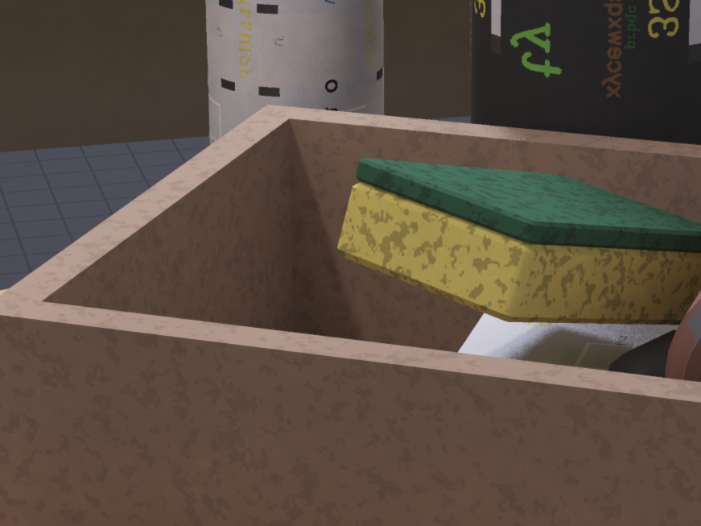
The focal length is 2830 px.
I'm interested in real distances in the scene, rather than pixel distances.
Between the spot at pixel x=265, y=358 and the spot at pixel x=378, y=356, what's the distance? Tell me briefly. 2.9 centimeters or so.
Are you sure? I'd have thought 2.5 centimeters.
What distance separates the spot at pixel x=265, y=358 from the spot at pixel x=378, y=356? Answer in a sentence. I'd say 2.9 centimeters.
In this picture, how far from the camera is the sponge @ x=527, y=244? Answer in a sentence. Its depth is about 71.4 centimeters.
